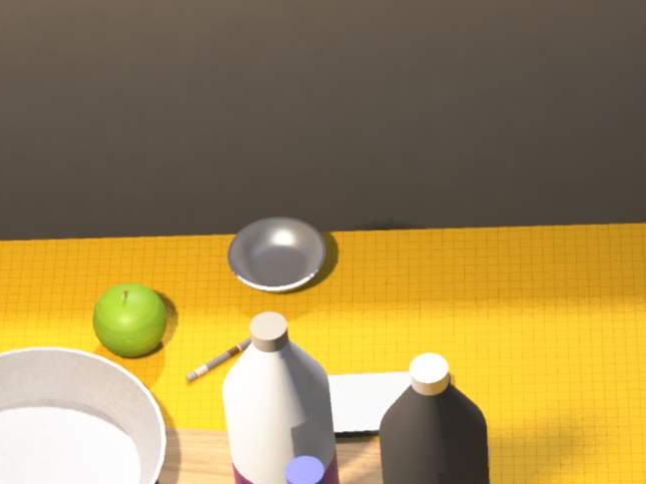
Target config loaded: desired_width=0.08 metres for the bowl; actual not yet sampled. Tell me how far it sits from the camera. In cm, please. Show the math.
Physical size ≈ 9.1 cm
Opposite edges: (228, 254), (324, 254)
Apparent size = 324 − 228 = 96 px
Focal length ≈ 3240 px
Depth = focal length × physical size / apparent size = 3240 × 9.1 / 96 = 307.1 cm
